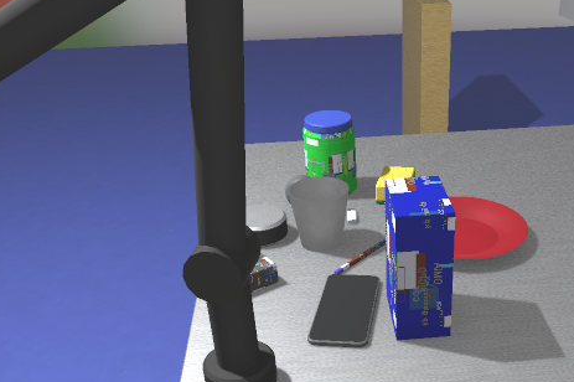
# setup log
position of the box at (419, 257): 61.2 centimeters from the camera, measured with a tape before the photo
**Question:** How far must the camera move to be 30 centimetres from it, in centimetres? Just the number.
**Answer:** 31.2

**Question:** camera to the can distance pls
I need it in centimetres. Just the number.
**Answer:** 80.8

